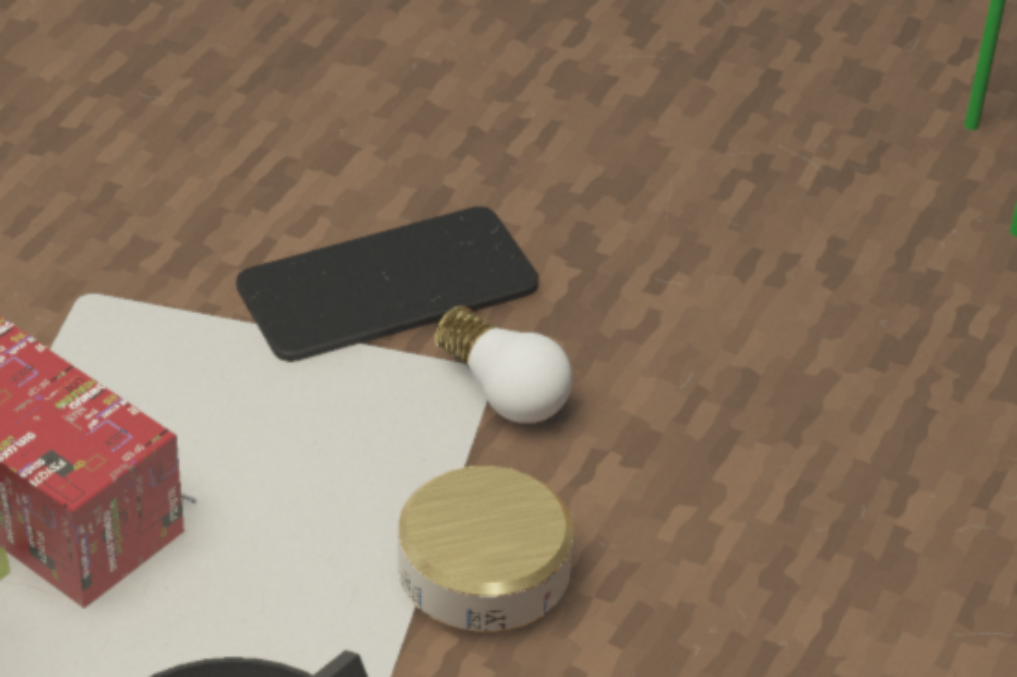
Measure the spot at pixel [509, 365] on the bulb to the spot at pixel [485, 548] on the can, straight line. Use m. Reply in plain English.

Straight-line distance, the spot at pixel [509, 365] on the bulb to the spot at pixel [485, 548] on the can: 0.12 m.

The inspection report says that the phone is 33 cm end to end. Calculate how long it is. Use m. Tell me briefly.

The longest visible dimension of the phone is 0.33 m.

